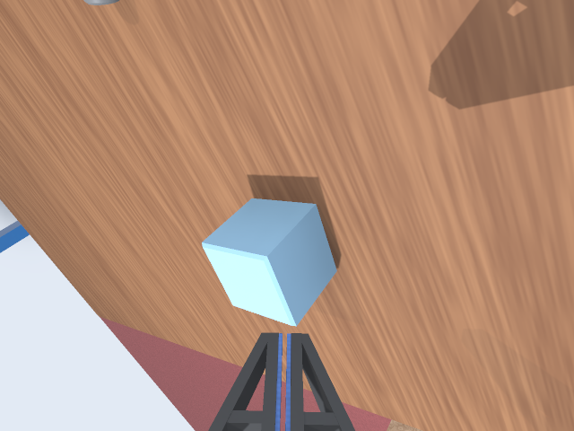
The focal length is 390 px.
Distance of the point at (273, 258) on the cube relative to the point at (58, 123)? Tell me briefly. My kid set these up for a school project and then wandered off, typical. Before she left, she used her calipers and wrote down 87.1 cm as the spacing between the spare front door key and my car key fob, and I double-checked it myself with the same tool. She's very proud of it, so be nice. Estimated: 22.2 cm.
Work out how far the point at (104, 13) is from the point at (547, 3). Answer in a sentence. That's roughly 17.8 cm.
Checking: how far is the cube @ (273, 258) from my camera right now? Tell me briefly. About 15.3 cm from the camera.
